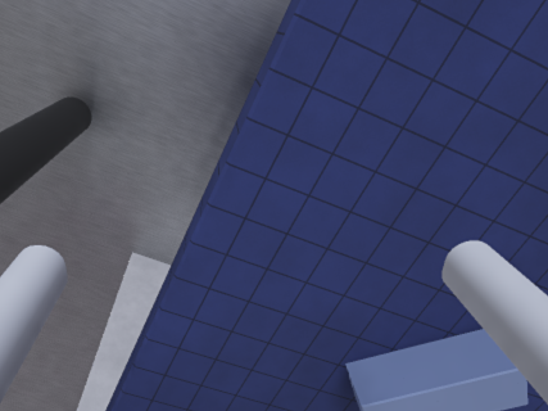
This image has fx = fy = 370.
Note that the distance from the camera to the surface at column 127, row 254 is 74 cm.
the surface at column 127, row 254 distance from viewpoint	74 cm
